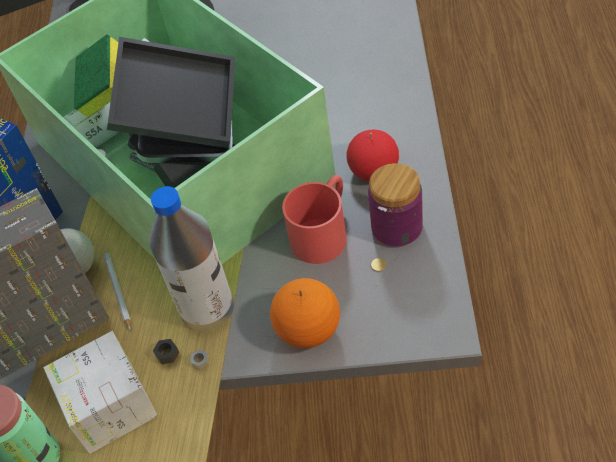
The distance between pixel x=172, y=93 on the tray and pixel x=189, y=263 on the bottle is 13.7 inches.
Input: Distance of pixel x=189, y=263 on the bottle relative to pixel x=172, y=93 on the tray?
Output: 13.7 inches
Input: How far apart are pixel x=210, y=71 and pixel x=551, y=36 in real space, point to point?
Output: 81.5 inches
